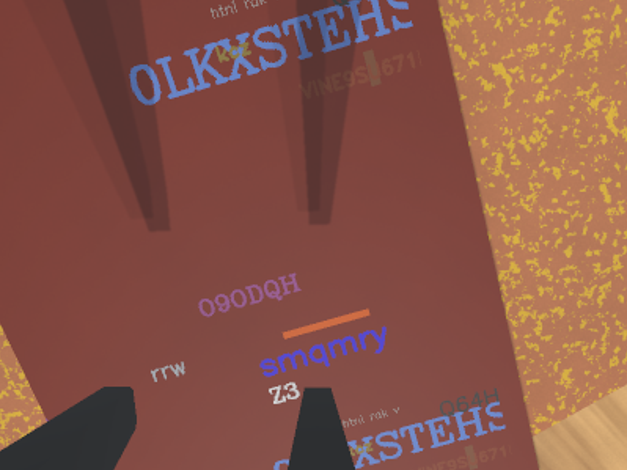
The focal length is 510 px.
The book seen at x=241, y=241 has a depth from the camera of 6 in.
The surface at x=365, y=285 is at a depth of 6 in.
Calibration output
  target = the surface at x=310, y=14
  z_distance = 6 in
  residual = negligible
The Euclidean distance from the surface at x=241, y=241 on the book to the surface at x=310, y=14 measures 3 in.
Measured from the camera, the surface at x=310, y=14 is 6 in away.
